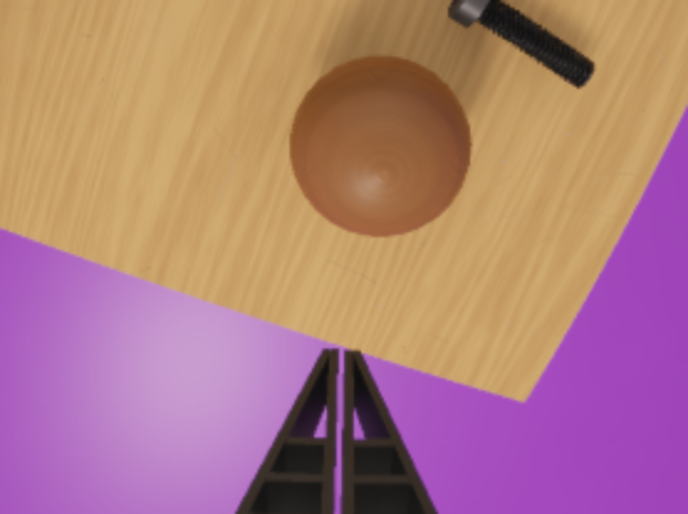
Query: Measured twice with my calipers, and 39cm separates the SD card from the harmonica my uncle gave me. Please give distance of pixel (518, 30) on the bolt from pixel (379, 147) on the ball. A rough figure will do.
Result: It comes to 7cm.
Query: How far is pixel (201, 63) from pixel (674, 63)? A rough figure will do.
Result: Close to 18cm.
